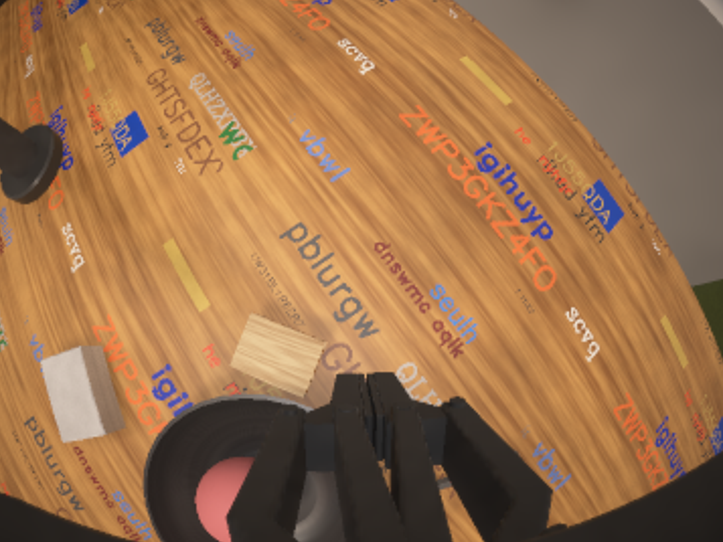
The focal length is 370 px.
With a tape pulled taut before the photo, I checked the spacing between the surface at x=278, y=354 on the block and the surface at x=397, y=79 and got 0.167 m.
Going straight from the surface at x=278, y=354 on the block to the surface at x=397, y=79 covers 0.167 m.
